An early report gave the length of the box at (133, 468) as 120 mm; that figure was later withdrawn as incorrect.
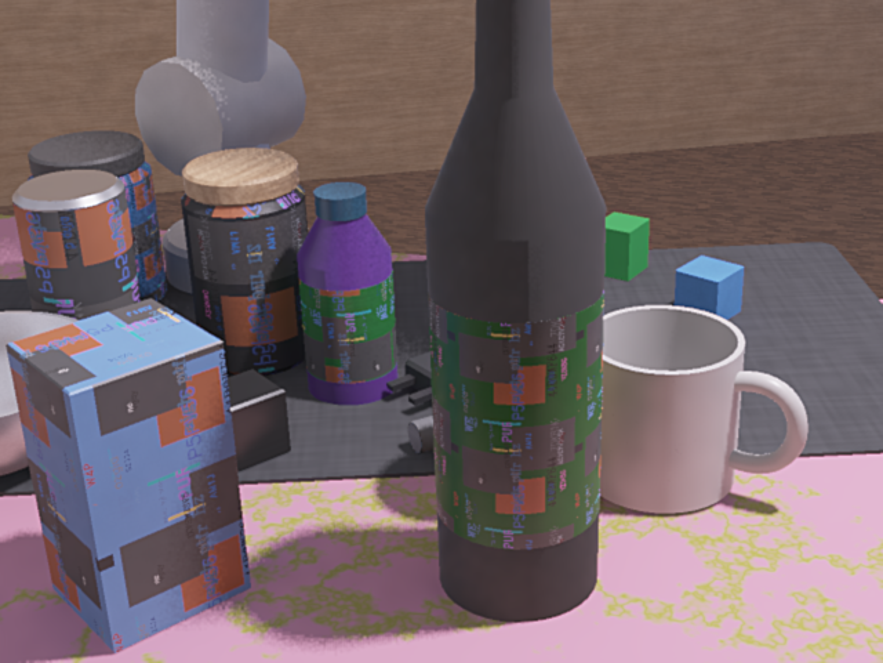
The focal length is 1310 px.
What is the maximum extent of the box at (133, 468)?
145 mm
